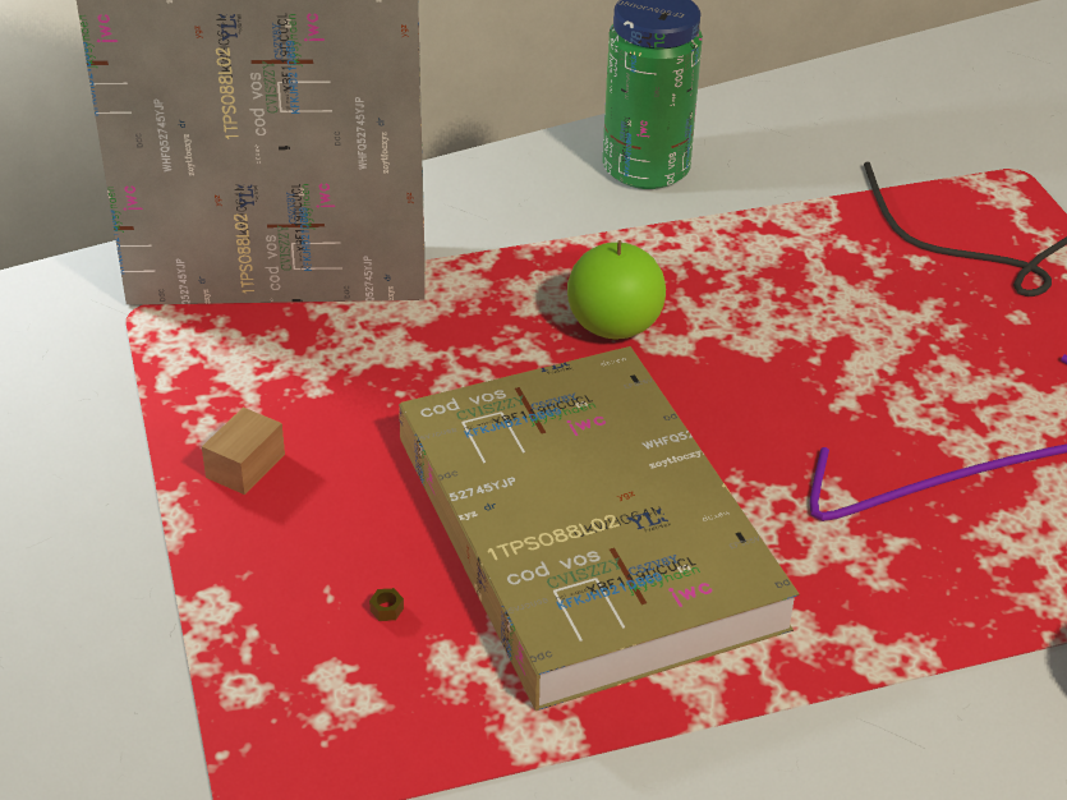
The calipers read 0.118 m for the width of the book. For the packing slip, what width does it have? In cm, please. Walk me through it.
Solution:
Actual span ≈ 11.8 cm (from the question)
No estimate is needed, so the answer is 11.8 cm.
